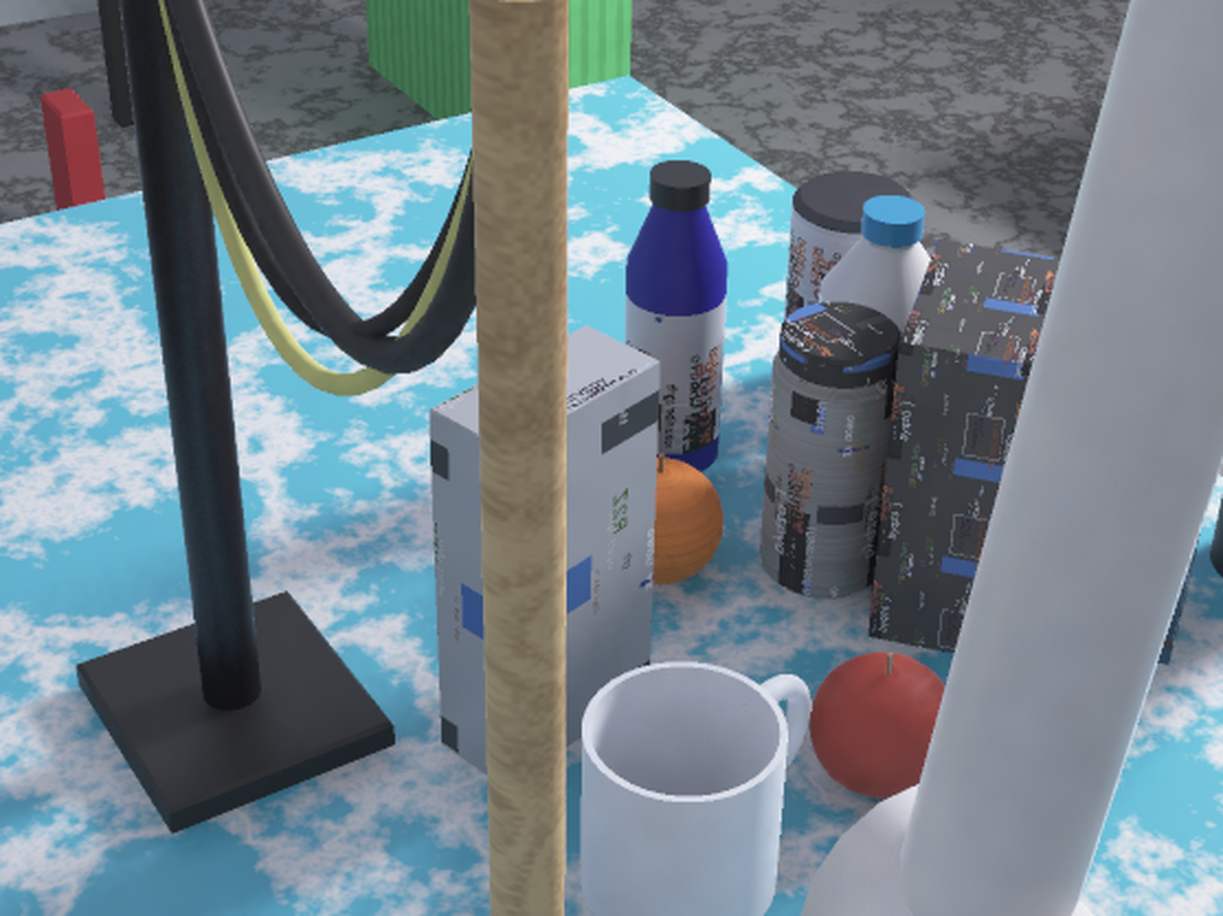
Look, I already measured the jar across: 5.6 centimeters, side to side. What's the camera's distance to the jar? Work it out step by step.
Real span ≈ 5.6 cm (from the question)
Edges: (766, 442), (886, 456)
Span in the image = √((886 - 766)² + (456 - 442)²) = 121 px
Focal length ≈ 2050 px
Distance = focal length × real span / span in the image = 2050 × 5.6 / 121 = 94.9 cm
